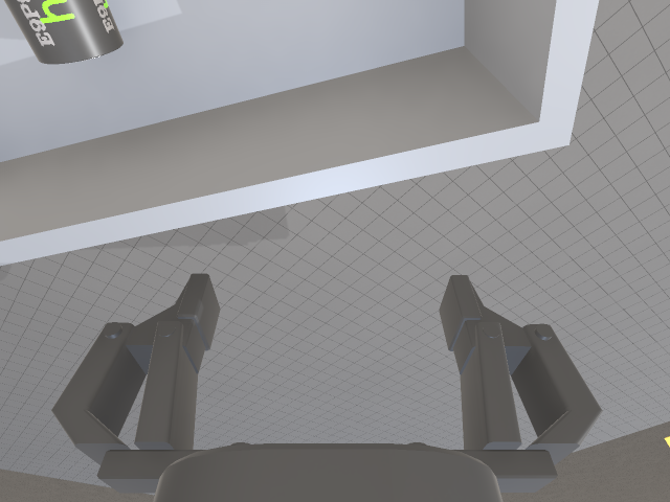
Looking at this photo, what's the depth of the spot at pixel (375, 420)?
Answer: 0.295 meters.
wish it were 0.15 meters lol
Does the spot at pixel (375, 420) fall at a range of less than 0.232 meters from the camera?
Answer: No.
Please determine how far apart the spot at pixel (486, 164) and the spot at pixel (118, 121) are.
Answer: 0.129 meters.
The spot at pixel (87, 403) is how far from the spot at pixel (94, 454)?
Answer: 0.012 meters.
